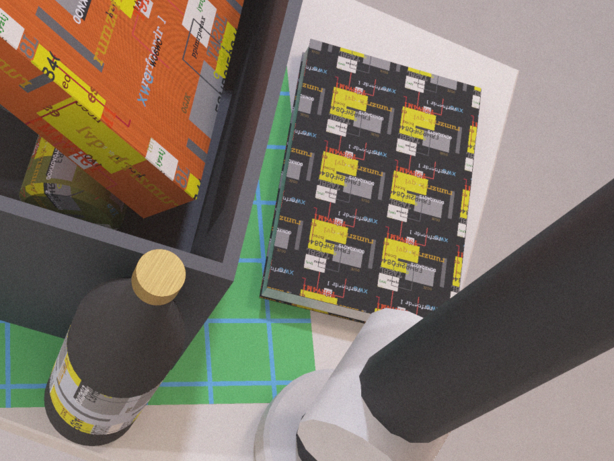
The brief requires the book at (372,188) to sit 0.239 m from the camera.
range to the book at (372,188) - 1.181 m.
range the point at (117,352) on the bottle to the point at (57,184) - 0.215 m.
